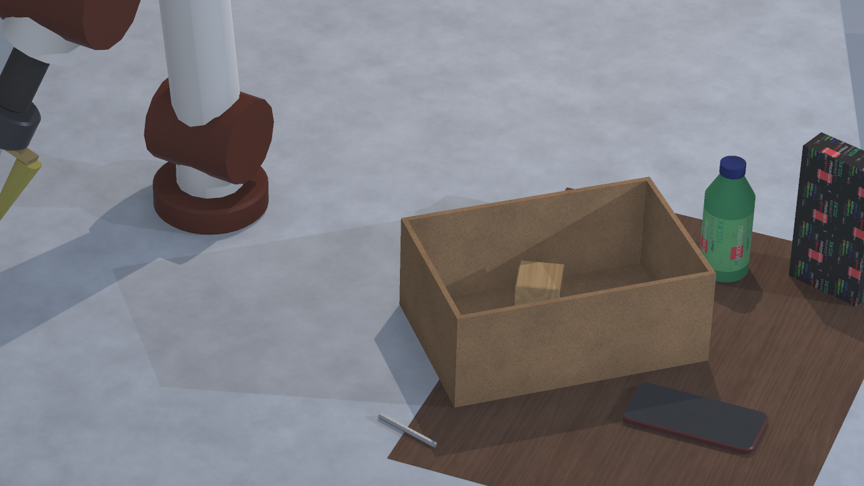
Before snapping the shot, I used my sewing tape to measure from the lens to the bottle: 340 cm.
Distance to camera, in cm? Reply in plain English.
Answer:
Depth: 340 cm.
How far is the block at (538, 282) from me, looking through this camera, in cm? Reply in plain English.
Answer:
It's 335 cm away.
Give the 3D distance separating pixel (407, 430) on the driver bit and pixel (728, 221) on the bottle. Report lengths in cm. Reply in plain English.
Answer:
Straight line: 47 cm.
